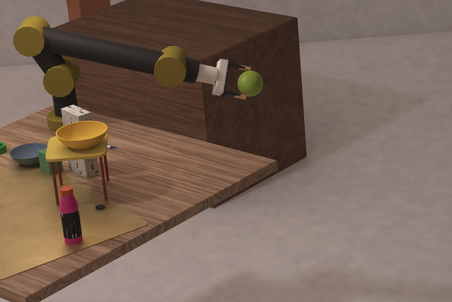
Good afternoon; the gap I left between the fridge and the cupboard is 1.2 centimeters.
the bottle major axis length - 14 centimeters
